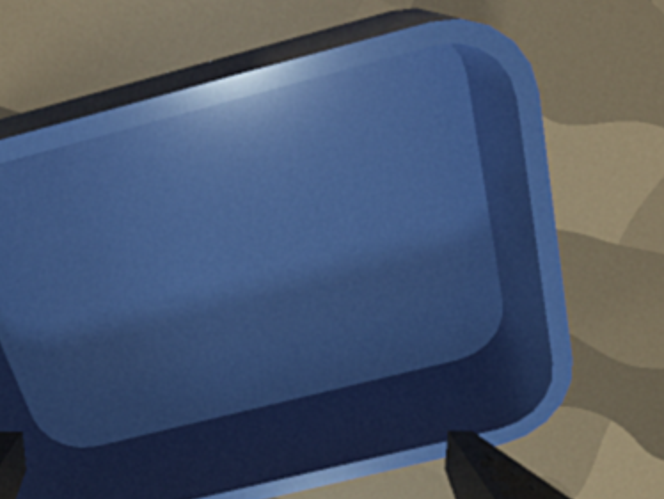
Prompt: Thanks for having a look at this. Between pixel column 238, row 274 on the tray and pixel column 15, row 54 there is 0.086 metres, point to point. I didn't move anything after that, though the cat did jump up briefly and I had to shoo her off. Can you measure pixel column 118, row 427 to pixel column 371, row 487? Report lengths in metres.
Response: approximately 0.087 m

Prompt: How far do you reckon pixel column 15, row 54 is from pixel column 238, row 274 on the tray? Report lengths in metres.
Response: 0.086 m

